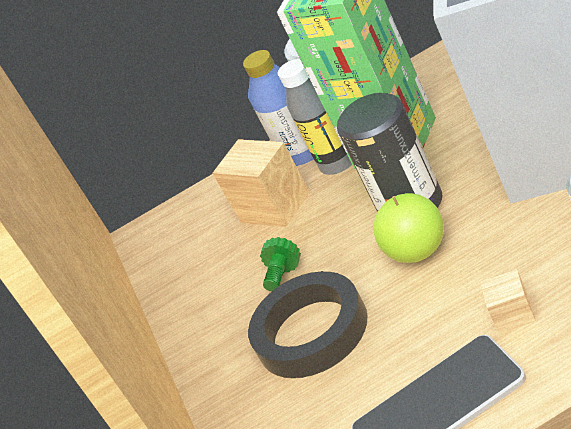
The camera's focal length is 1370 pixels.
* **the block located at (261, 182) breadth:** 0.08 m
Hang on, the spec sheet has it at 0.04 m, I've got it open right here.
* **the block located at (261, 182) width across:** 0.04 m
